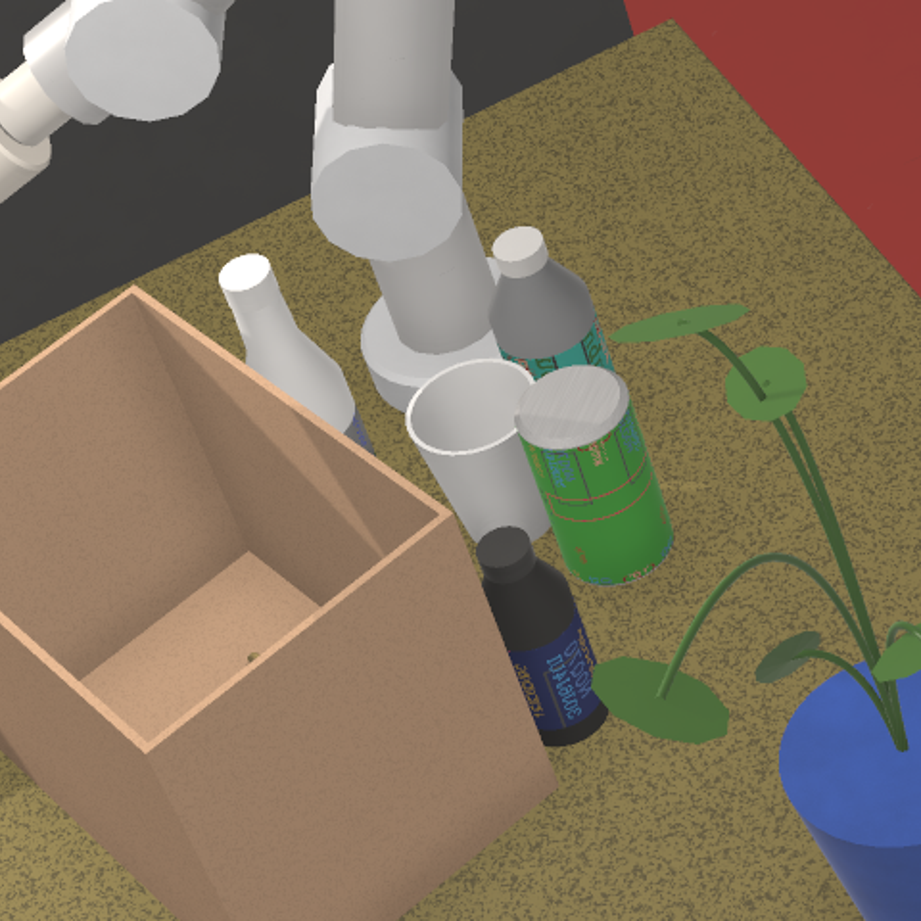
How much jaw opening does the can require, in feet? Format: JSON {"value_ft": 0.2}
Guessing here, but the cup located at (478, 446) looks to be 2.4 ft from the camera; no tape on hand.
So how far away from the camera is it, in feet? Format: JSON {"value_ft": 6.5}
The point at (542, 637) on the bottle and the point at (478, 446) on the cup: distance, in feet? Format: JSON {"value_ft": 0.7}
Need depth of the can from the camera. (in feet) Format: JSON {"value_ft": 6}
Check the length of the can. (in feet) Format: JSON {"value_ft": 0.4}
